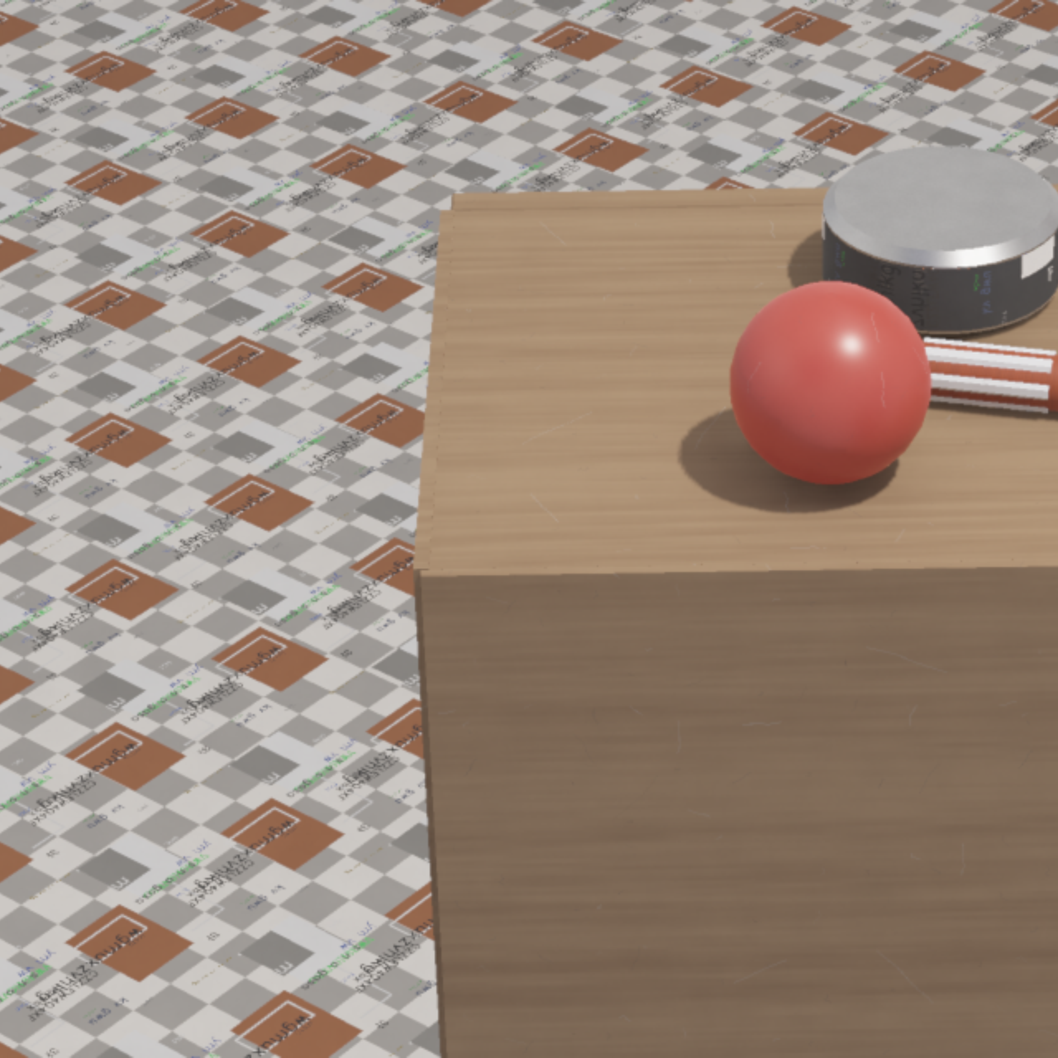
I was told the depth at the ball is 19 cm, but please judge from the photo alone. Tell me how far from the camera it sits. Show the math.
Real span: about 6.5 cm
Opposite edges: (729, 382), (929, 382)
Span in pixels = 929 - 729 = 200 px
Focal length: about 4380 px
Distance from the camera = focal length * real span / span in pixels = 4380 * 6.5 / 200 = 142.3 cm
